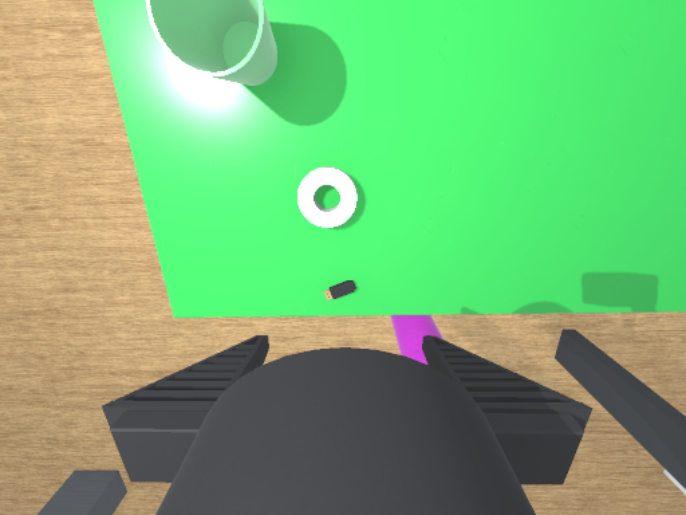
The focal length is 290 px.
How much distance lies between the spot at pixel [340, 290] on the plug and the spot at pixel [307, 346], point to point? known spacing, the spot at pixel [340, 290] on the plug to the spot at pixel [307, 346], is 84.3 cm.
84.3 cm
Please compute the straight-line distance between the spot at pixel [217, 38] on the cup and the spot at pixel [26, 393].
165.6 cm
